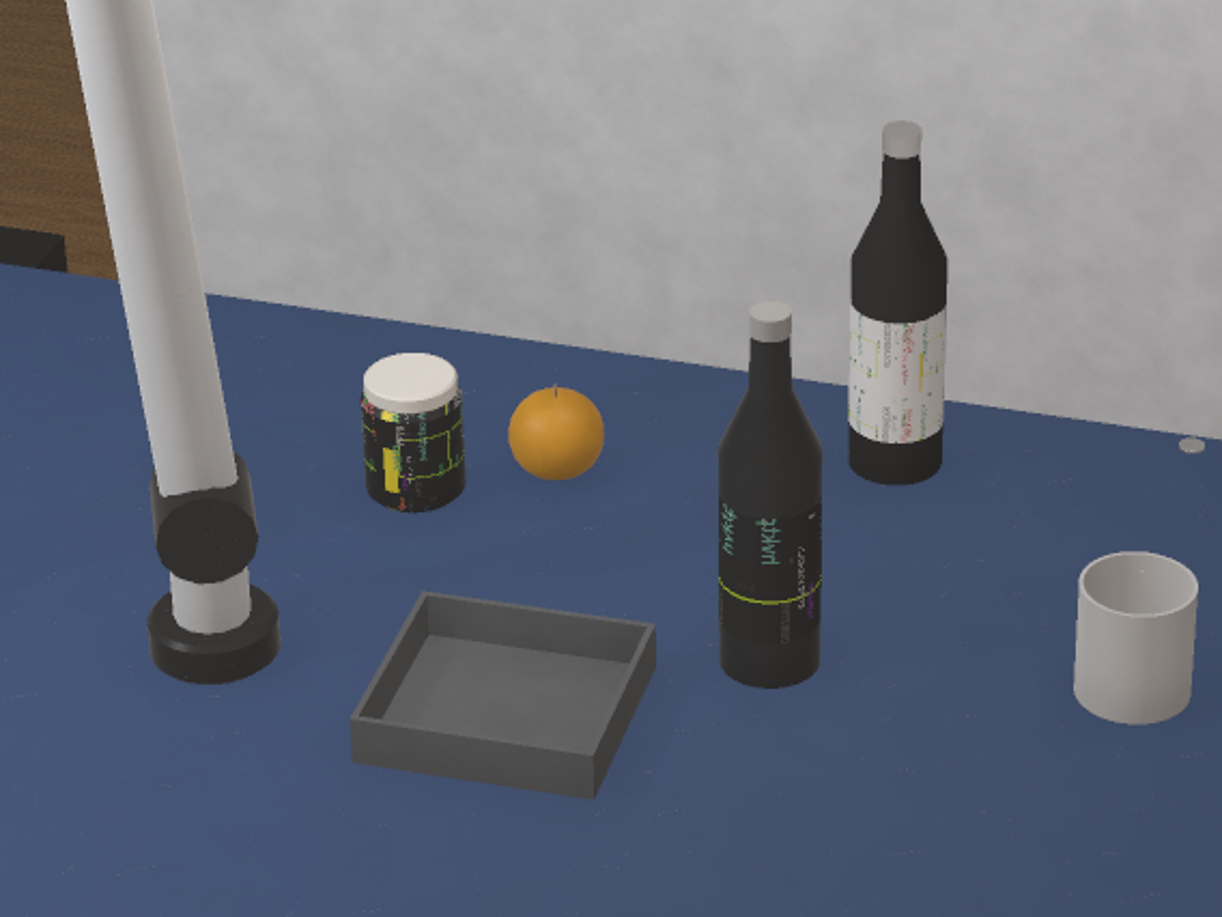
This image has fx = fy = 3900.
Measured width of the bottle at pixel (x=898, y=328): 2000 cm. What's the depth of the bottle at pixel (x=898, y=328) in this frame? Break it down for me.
2000 cm can't be right, so I'll go by the picture.
Actual size ≈ 7.4 cm
Endpoints: (849, 302), (944, 304)
Size in pixels = √((944 − 849)² + (304 − 302)²) = 95 px
Distance from the camera = focal length × actual size / size in pixels = 3900 × 7.4 / 95 = 303.8 cm
